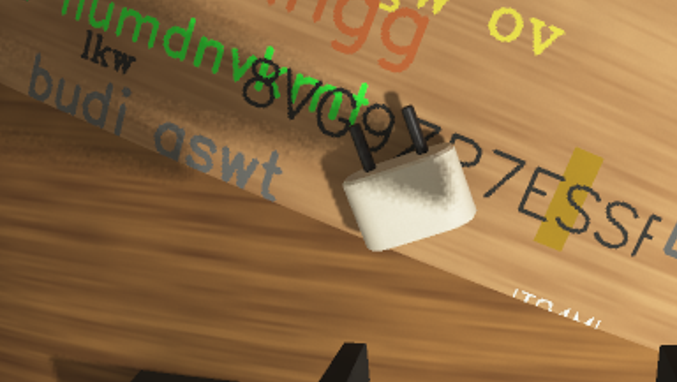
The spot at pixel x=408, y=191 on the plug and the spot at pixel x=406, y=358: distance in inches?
3 inches

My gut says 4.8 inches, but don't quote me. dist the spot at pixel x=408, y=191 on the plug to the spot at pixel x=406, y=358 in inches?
3 inches

